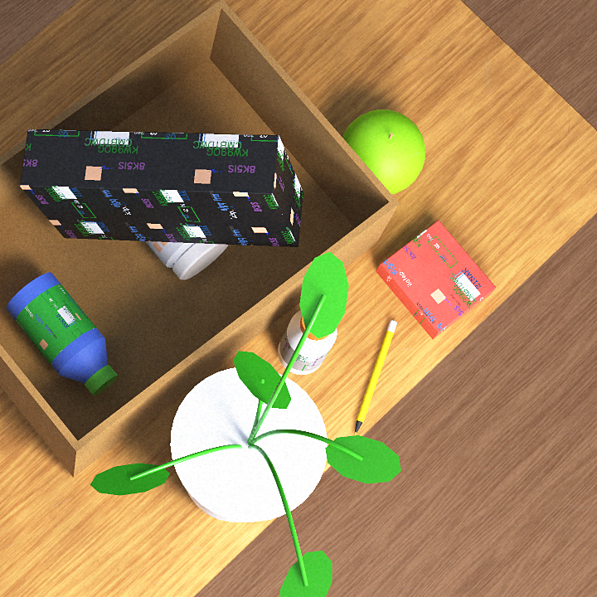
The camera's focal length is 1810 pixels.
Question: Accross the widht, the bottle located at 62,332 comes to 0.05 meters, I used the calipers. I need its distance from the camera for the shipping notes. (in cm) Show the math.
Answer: Actual span = 5.0 cm (given)
Opposite edges: (43, 355), (89, 318)
Apparent span = √((89 - 43)² + (355 - 318)²) = 59 px
Depth = focal length × actual span / apparent span = 1810 × 5.0 / 59 = 153.4 cm
